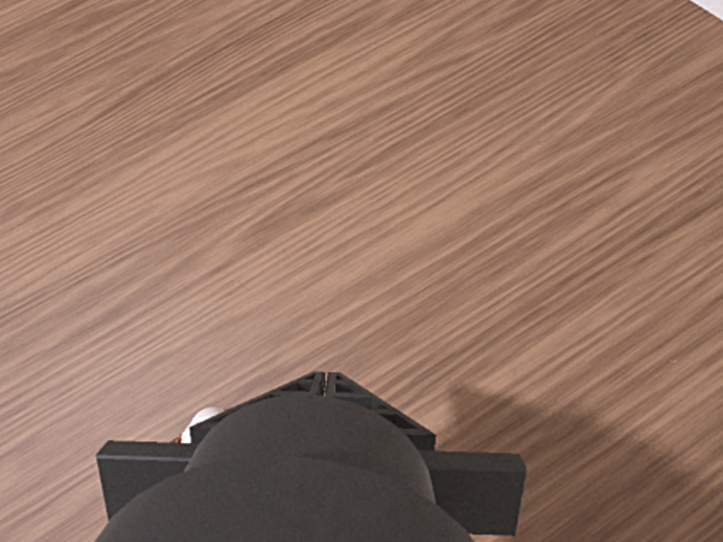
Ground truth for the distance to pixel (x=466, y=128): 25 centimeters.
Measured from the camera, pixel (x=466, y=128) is 25 centimeters away.
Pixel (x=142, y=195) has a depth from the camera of 25.4 centimeters.
